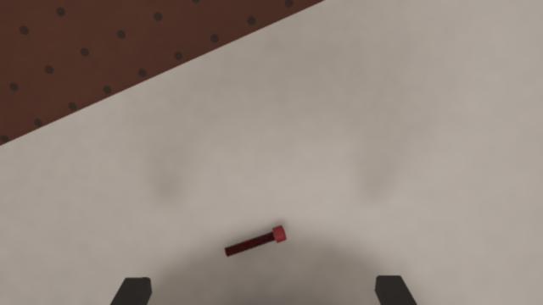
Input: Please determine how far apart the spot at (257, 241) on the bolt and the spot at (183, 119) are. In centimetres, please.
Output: 6.9
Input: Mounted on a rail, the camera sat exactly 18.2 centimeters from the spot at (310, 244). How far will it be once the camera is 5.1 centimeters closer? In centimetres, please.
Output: 13.1
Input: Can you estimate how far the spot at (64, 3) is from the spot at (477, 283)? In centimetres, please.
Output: 23.9
